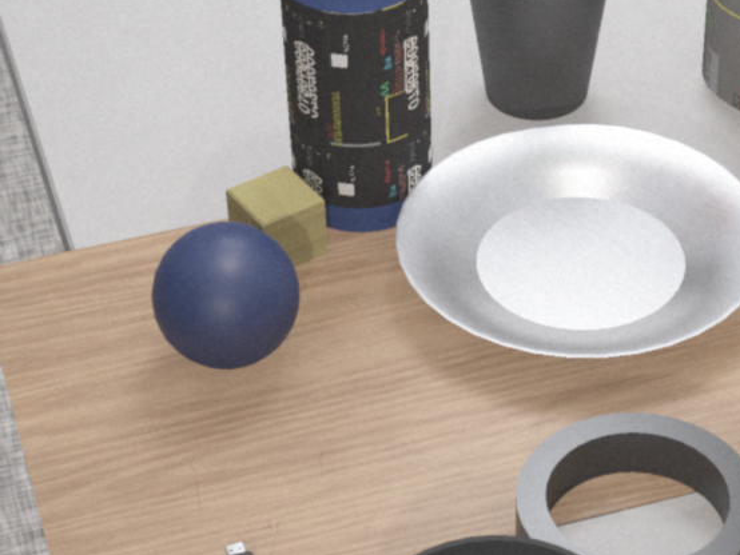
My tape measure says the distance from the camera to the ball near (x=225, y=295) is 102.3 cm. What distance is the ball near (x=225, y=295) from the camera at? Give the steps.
Distance from the camera ≈ 102.3 cm (your figure)
There's nothing to calculate: the depth is 102.3 cm.
